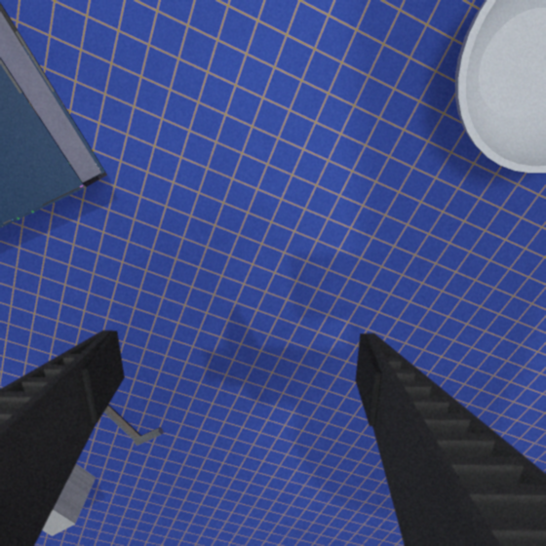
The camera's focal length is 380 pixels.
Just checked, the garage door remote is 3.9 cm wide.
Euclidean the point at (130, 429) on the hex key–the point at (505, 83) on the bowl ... 32.2 cm
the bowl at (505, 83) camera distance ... 18.7 cm
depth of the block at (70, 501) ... 29.3 cm
